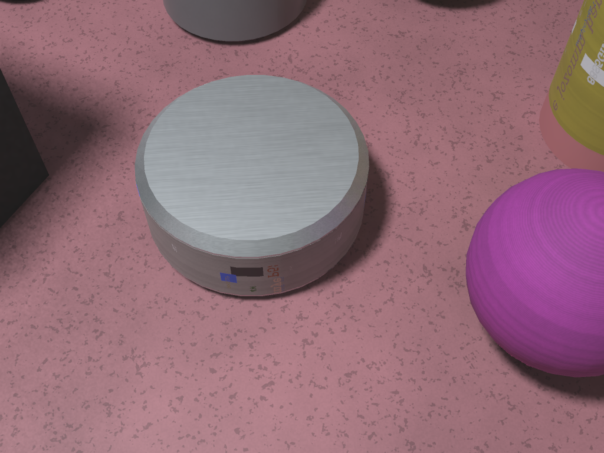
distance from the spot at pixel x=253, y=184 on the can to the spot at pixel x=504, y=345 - 0.099 meters
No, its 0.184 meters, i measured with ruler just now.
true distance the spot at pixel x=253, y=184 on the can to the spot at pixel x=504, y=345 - 0.184 meters
